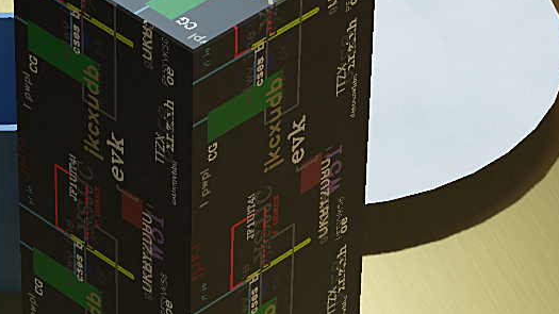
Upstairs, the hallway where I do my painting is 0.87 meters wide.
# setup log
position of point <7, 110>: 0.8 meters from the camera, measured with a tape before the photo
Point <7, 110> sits 0.8 meters from the camera.
